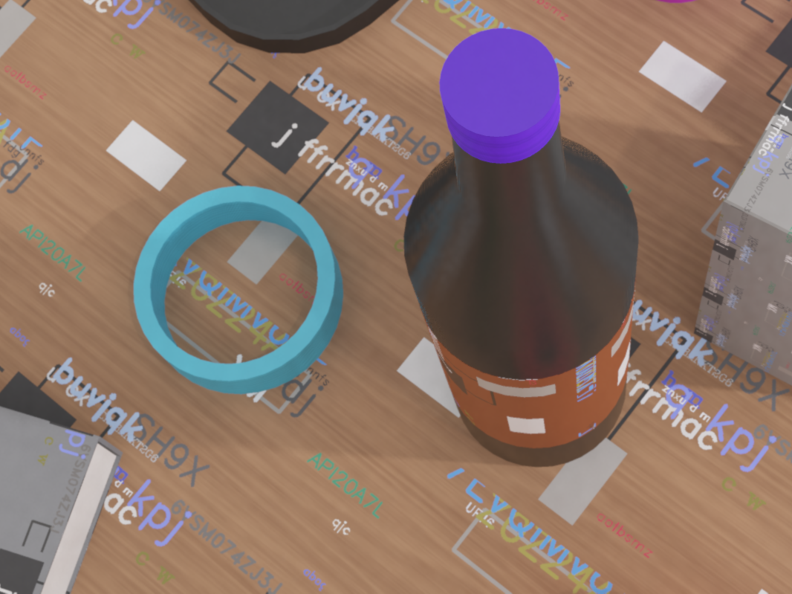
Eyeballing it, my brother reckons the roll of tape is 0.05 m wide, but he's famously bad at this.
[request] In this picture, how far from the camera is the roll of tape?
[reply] That's 0.69 m.
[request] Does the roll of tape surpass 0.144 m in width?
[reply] nope
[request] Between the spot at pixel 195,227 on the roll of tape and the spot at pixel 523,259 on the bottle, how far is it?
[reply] Just about 0.282 m.
